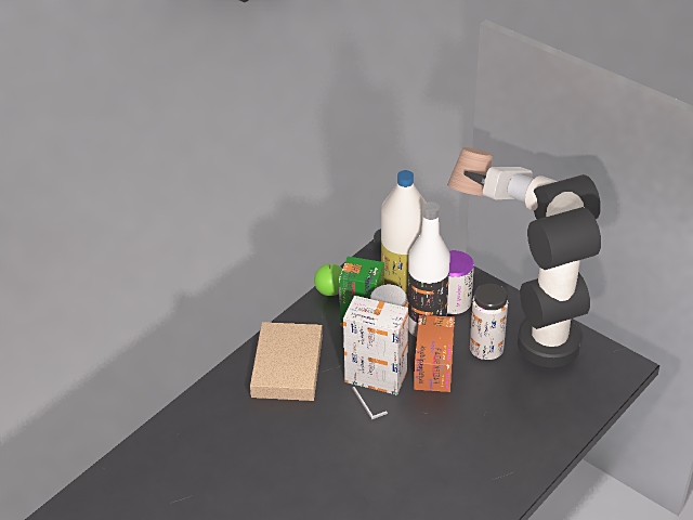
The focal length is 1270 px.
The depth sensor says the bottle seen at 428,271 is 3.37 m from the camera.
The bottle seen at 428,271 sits 3.37 m from the camera.
